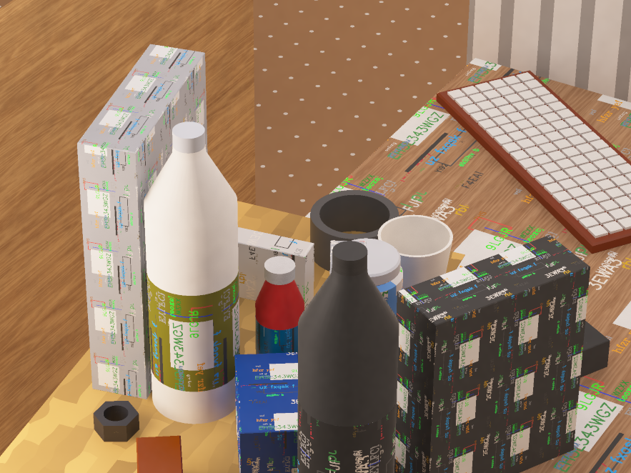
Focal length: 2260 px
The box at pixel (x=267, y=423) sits 209 centimetres from the camera.
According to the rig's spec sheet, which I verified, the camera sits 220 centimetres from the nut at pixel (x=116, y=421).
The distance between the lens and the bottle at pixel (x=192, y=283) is 213 centimetres.
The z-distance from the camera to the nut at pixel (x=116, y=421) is 220 centimetres.
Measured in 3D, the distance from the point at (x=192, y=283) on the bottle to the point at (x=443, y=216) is 49 centimetres.
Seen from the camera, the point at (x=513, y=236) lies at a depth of 251 centimetres.
